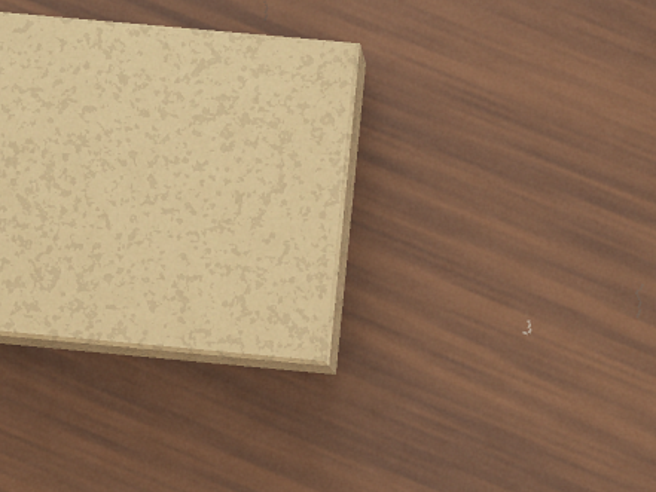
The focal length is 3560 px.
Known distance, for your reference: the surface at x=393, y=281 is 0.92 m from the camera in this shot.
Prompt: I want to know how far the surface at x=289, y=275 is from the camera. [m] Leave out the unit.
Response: 0.885

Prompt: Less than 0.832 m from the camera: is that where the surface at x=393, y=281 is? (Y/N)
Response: N.

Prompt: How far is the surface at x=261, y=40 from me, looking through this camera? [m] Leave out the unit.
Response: 0.891

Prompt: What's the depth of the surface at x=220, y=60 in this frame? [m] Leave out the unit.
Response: 0.891

